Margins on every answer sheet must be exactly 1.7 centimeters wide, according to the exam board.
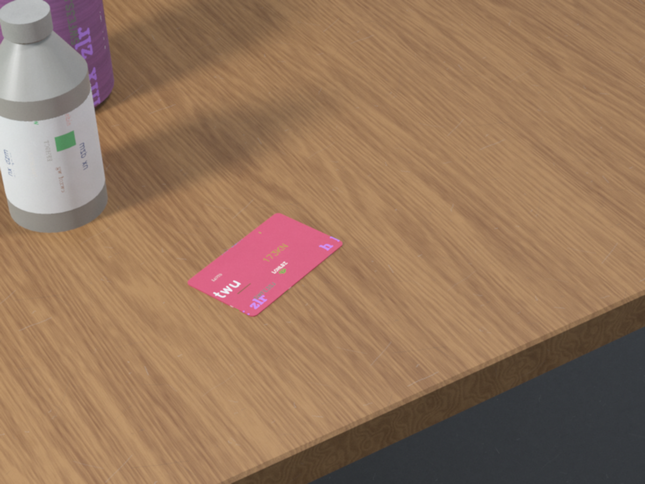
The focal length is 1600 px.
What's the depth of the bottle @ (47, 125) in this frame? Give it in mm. 956 mm
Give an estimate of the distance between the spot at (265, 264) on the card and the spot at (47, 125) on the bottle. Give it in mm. 155 mm
